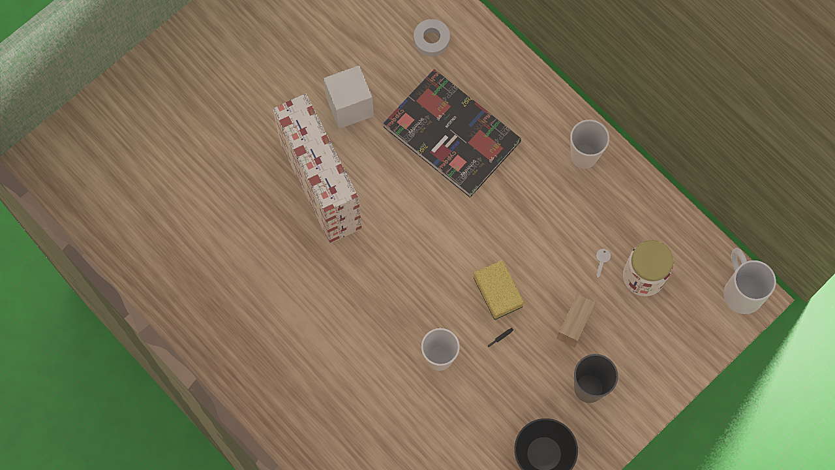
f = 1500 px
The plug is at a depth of 8.6 feet.
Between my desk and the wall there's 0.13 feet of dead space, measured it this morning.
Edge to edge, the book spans 0.5 feet.
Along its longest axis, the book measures 0.7 feet.
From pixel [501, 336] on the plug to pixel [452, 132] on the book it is 1.3 feet.
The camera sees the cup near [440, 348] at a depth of 8.6 feet.
